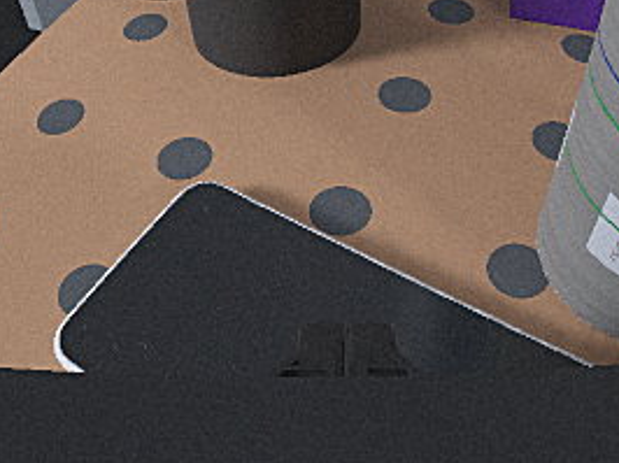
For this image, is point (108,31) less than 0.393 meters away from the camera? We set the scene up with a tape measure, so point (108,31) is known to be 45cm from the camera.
No.
